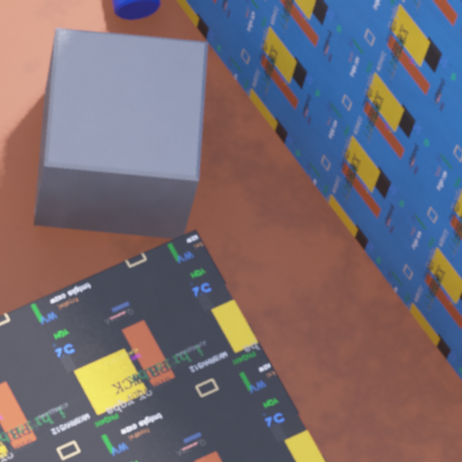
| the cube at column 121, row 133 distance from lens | 1.33 m |
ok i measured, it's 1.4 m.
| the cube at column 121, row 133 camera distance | 1.4 m |
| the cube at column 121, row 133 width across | 0.06 m |
